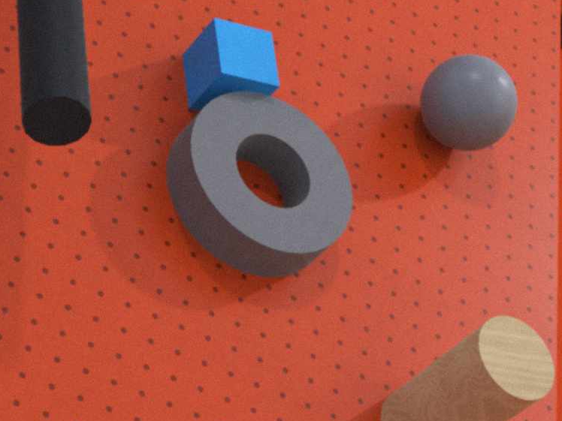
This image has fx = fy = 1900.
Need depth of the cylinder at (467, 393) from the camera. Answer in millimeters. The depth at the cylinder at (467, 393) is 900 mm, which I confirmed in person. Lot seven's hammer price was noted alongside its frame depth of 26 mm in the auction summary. 900 mm.
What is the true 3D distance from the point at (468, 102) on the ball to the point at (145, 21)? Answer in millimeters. 183 mm.
